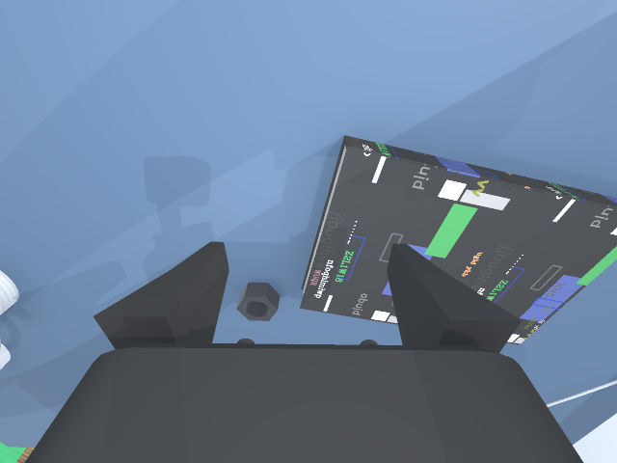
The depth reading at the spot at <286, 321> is 27.7 centimeters.
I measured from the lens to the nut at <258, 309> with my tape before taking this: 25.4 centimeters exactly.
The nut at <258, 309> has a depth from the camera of 25.4 centimeters.
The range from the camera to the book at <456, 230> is 18 centimeters.
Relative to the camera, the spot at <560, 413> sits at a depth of 37 centimeters.
